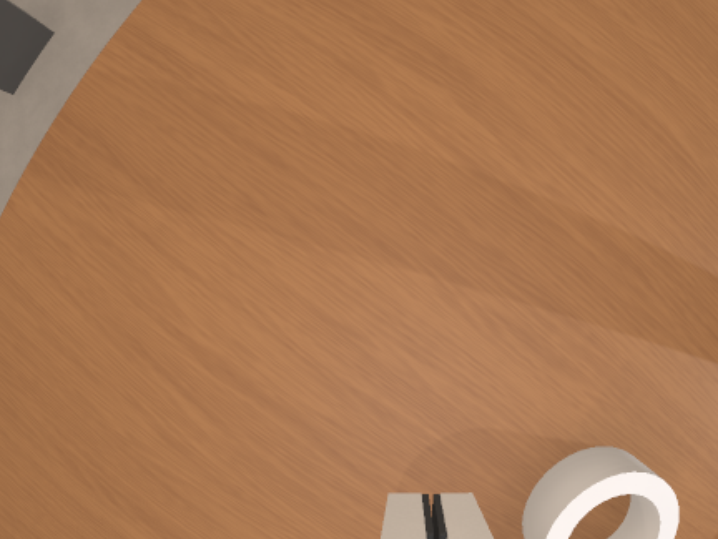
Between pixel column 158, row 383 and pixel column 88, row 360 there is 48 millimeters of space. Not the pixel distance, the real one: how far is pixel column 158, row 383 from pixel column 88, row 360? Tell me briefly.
Based on your figure, 48 millimeters.
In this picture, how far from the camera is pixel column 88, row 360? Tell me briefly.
Depth: 258 millimeters.
